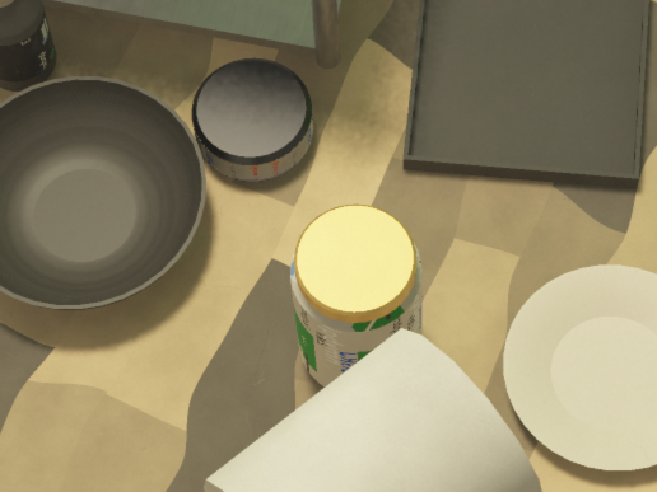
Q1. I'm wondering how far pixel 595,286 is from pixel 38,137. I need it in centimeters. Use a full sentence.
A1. Going straight from pixel 38,137 to pixel 595,286 covers 41 centimeters.

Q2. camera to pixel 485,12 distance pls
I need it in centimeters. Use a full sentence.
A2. Along the camera's viewing axis, pixel 485,12 is 169 centimeters out.

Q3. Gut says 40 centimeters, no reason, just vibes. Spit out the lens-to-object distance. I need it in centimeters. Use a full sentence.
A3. The scene depth at pixel 485,12 is 169 centimeters.

